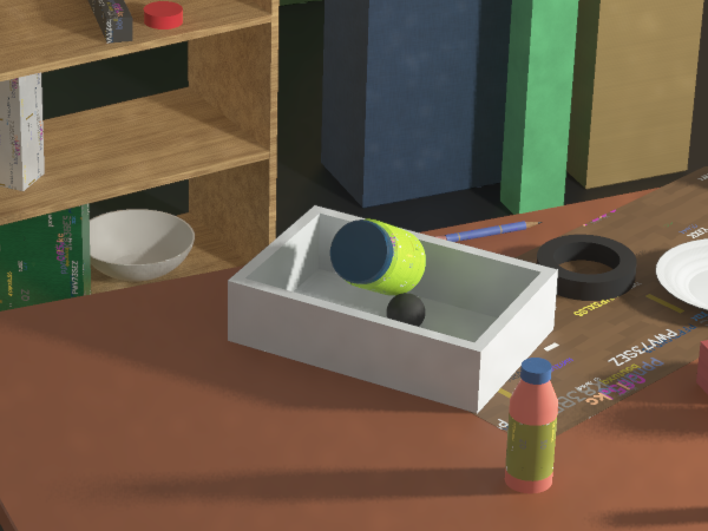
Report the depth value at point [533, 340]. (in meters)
around 2.86 metres
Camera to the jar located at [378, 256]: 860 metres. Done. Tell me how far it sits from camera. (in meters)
It looks closer to 2.79 metres, so I'd double-check that 860 metres.
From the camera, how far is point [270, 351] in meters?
around 2.84 metres
